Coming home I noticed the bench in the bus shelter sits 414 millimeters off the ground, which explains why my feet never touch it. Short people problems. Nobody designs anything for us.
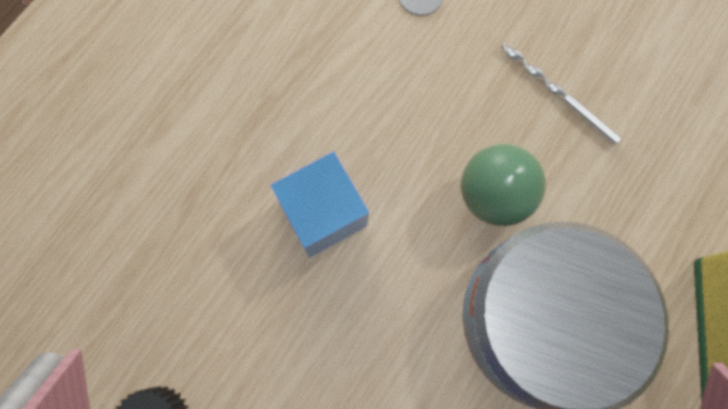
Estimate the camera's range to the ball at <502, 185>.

Estimated at 260 millimeters.

